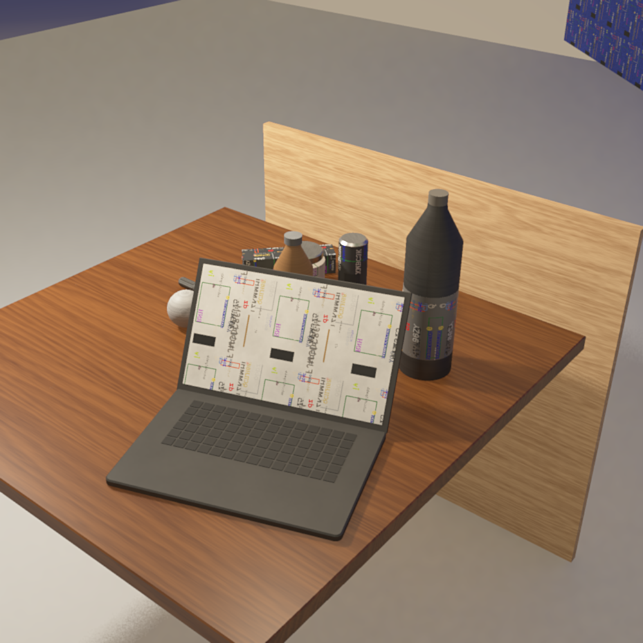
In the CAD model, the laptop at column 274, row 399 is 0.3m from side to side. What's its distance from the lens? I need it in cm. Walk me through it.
Physical span = 30.0 cm (as stated)
Edges: (180, 369), (389, 421)
Span in the image = sqrt((389 - 180)^2 + (421 - 369)^2) = 215 px
Focal length: about 910 px
Distance from the camera = focal length * physical span / span in the image = 910 * 30.0 / 215 = 127.0 cm
